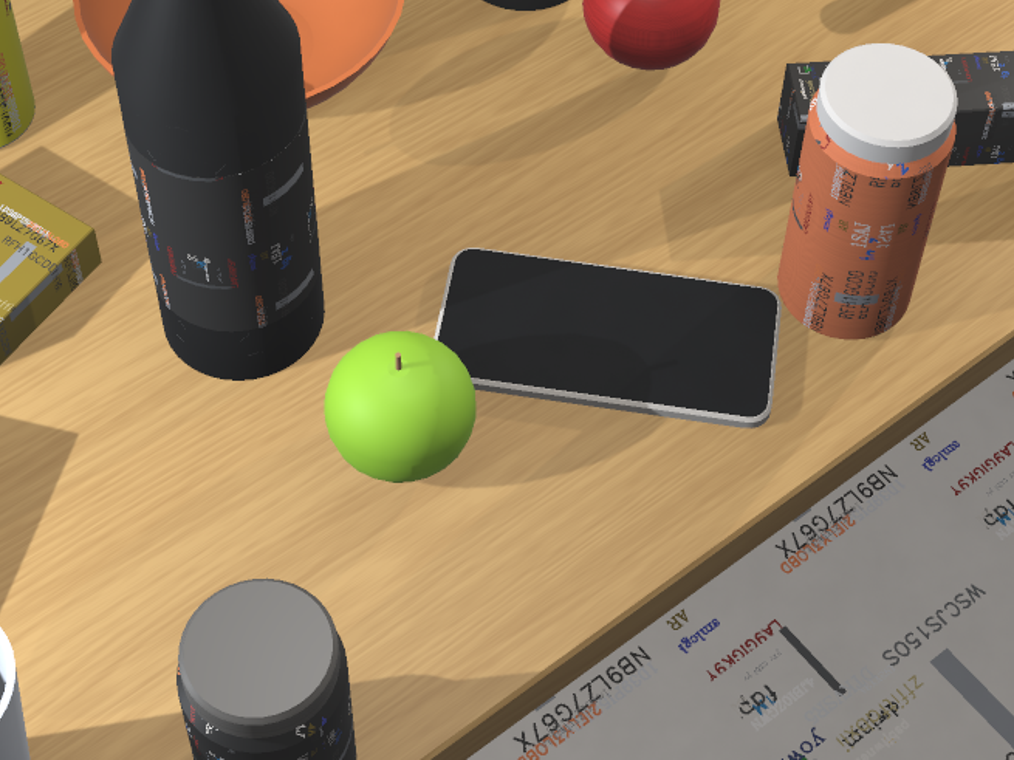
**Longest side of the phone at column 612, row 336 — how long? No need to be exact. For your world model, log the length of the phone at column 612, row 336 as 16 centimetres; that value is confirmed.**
16 centimetres

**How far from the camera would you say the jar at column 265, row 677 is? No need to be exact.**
roughly 79 centimetres

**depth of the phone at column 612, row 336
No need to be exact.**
roughly 102 centimetres

